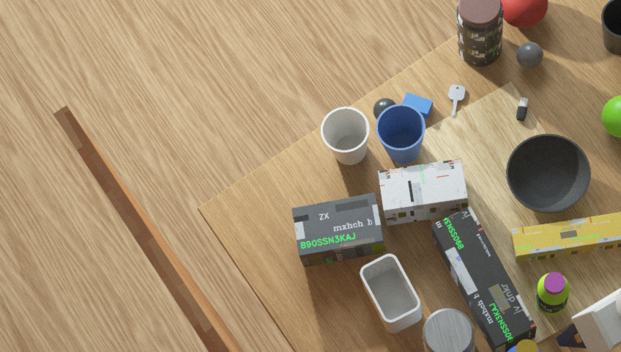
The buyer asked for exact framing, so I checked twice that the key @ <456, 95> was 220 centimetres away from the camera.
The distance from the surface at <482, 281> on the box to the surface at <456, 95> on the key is 33 centimetres.
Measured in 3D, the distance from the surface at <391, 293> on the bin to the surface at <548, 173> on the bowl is 31 centimetres.
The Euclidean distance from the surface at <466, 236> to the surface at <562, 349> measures 22 centimetres.
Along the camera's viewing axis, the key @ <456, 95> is 220 centimetres out.
